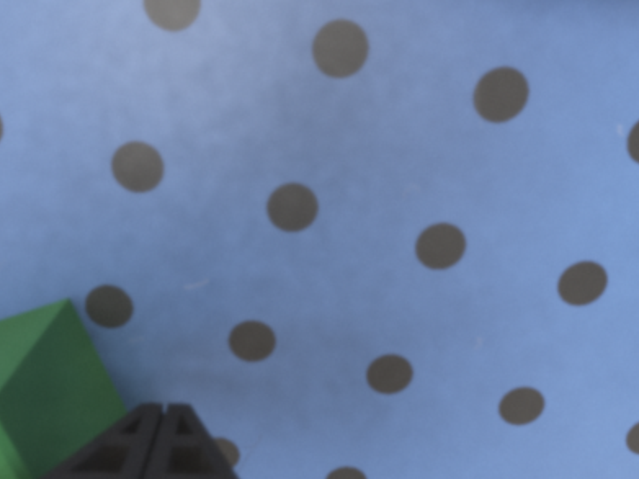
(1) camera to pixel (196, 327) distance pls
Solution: approximately 11.9 cm
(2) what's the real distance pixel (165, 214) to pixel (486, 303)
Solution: approximately 7.1 cm
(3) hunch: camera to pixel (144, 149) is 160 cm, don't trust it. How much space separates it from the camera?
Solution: approximately 10.4 cm
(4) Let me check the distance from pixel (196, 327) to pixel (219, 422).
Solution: approximately 2.5 cm
